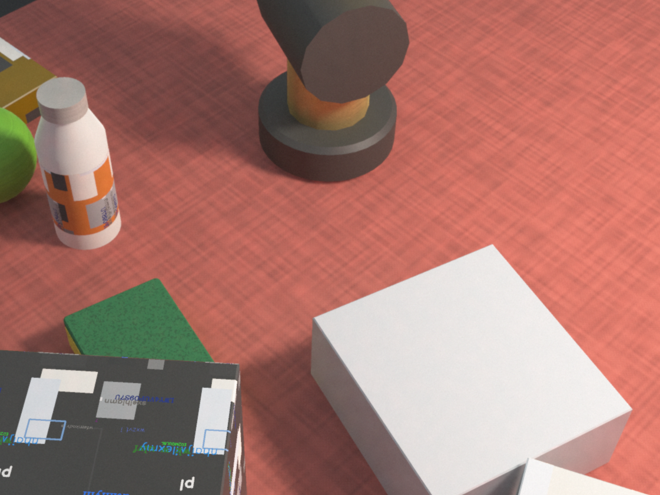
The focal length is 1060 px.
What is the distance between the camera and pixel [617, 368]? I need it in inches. 26.9 in.
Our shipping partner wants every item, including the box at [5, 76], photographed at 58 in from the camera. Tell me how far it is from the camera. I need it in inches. 32 in.
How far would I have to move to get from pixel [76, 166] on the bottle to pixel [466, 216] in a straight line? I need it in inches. 11 in.
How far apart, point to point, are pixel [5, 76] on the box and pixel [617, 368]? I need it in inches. 19.7 in.
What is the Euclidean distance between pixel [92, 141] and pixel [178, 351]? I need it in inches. 5.8 in.
